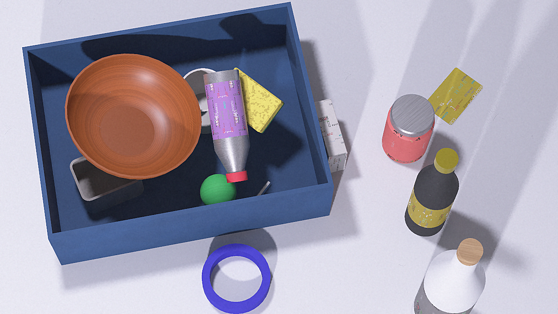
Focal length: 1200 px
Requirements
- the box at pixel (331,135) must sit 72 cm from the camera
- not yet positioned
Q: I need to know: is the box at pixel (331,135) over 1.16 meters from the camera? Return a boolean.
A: true
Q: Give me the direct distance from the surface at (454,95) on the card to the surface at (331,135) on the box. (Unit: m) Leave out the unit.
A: 0.23
